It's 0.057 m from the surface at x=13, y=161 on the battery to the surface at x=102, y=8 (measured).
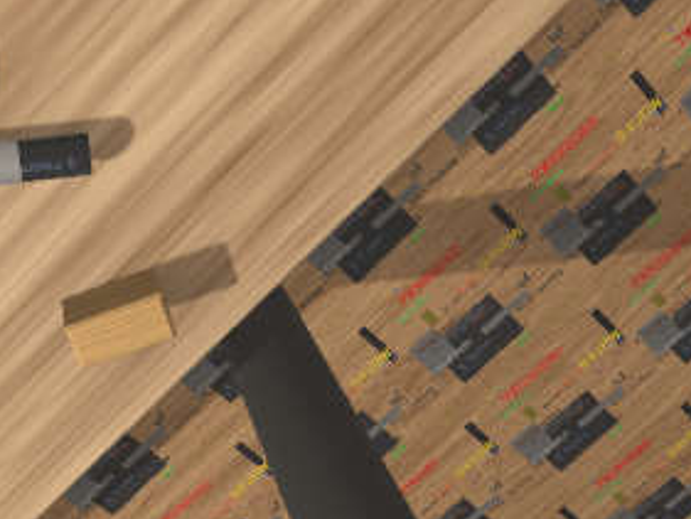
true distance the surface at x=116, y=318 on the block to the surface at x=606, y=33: 1.047 m
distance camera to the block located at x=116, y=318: 0.338 m
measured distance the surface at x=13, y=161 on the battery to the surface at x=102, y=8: 0.057 m
